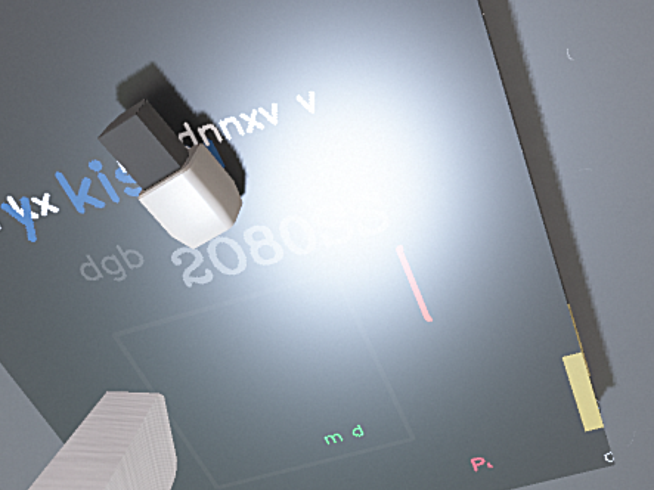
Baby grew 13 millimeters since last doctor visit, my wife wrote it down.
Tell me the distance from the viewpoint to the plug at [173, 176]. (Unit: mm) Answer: approx. 206 millimeters
